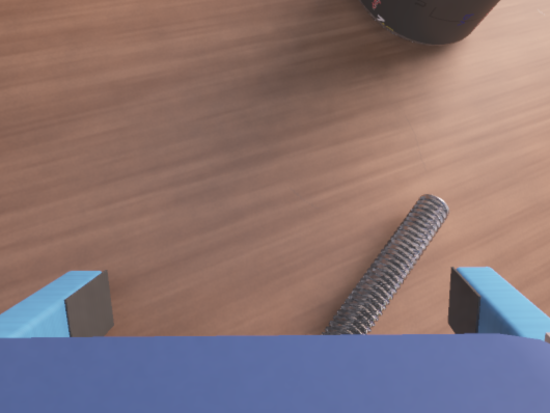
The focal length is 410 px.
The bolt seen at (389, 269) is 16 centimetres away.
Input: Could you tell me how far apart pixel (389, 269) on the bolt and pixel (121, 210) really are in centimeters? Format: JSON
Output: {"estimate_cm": 10.7}
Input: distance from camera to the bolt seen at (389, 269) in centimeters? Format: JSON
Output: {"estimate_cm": 16}
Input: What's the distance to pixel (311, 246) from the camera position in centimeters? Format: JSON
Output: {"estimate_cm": 17.6}
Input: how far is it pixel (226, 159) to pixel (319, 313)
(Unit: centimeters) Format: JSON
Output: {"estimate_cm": 7.6}
